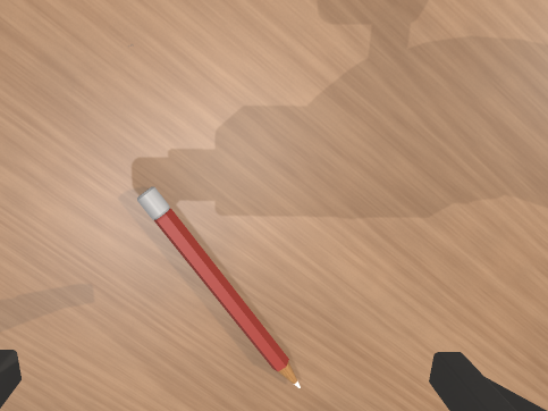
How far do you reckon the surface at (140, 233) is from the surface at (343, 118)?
Approximately 4.3 inches.
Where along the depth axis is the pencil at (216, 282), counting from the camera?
Its depth is about 7.5 inches.
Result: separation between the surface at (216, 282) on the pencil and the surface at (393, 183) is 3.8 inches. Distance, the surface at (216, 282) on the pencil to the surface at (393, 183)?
3.8 inches, as you mentioned.
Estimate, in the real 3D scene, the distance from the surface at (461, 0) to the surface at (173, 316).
I get 7.6 inches.
